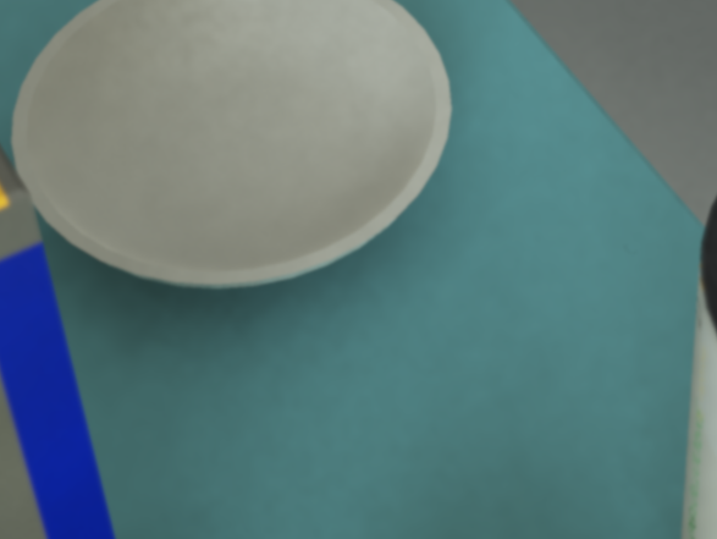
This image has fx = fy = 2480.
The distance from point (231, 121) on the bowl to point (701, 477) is 0.18 meters.
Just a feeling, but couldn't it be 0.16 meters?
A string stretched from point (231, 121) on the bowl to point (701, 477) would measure 0.18 meters.
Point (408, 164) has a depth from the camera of 0.5 meters.
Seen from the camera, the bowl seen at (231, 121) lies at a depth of 0.52 meters.
